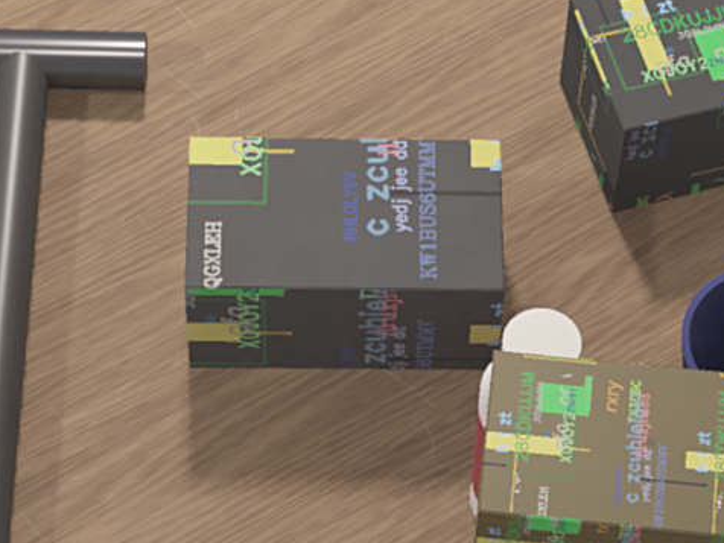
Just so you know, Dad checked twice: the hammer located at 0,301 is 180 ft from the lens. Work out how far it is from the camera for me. About 4.2 ft, going by the photo. Is 180 ft a typo?
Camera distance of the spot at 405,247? ~4.1 ft
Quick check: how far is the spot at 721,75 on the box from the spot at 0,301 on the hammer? ~1.1 ft
